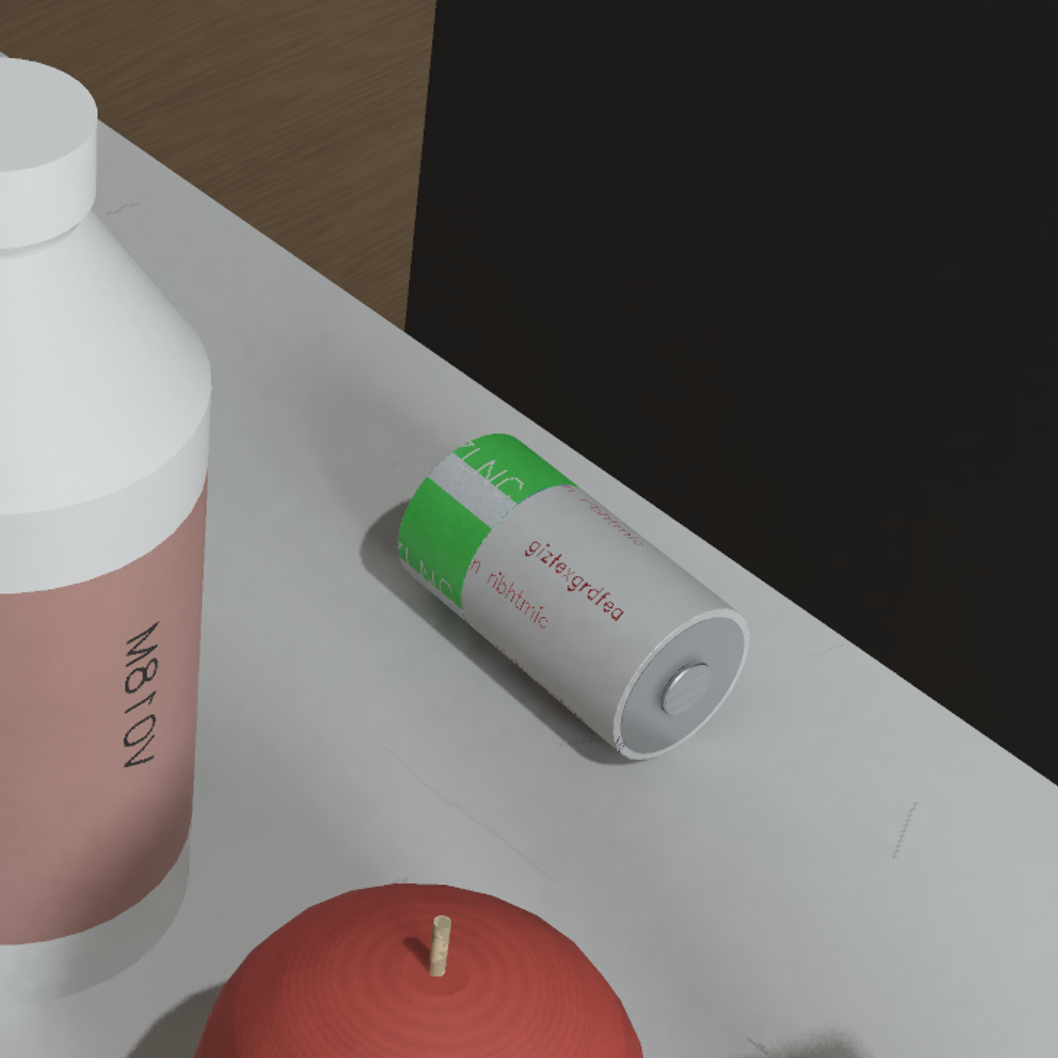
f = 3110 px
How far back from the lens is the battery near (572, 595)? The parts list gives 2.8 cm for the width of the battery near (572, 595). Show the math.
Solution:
Real size = 2.8 cm (given)
Endpoints: (517, 662), (626, 524)
Apparent size = √((626 - 517)² + (662 - 524)²) = 176 px
Depth = focal length · real size / apparent size = 3110 · 2.8 / 176 = 49.5 cm
